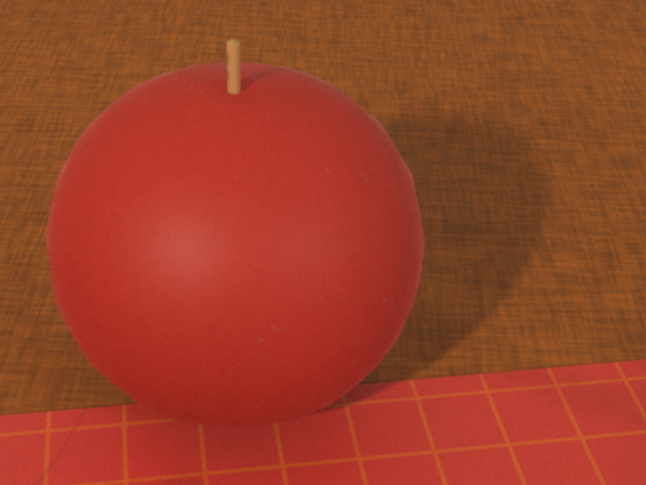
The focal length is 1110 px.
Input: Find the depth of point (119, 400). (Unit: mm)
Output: Roughly 249 mm
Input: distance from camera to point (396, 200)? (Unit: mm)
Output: Roughly 214 mm
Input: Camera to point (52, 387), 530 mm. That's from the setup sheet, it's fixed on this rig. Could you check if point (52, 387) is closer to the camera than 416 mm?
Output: No
